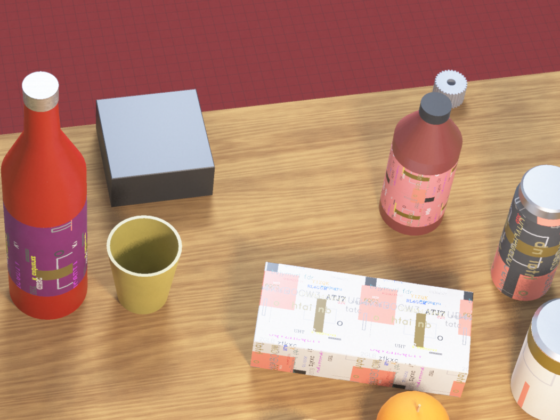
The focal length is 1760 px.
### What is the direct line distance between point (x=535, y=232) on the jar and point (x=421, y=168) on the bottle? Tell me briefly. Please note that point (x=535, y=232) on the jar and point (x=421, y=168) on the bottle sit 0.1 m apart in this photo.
According to the information above, 0.1 m.

